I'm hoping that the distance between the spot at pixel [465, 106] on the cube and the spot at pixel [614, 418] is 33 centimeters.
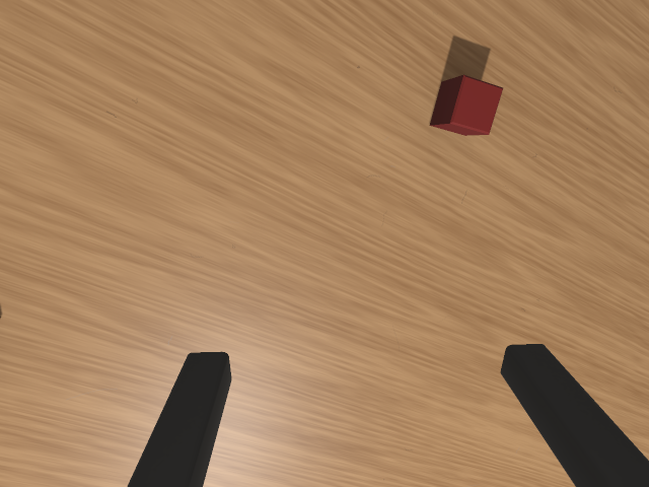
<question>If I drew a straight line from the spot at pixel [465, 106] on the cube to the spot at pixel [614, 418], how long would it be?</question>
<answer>Just about 35 centimeters.</answer>
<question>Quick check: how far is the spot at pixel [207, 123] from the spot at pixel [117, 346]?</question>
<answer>15 centimeters or so.</answer>
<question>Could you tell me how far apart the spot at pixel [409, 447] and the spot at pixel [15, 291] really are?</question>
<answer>roughly 31 centimeters</answer>
